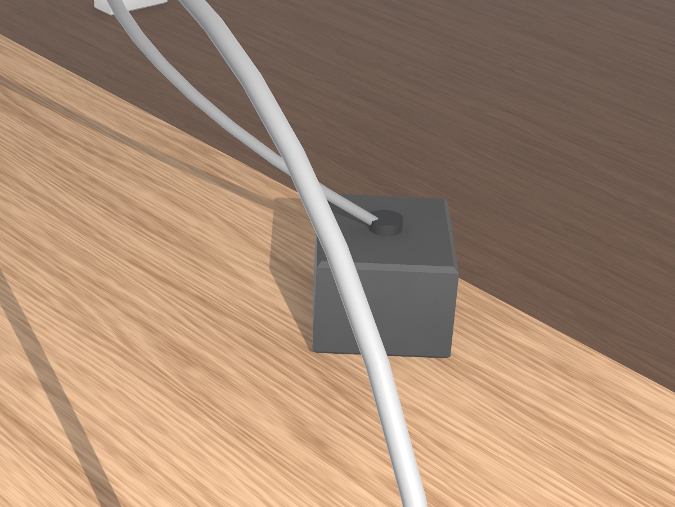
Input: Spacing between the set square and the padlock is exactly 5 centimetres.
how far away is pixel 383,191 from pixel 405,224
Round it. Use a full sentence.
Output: The distance from pixel 405,224 to pixel 383,191 is 185 centimetres.
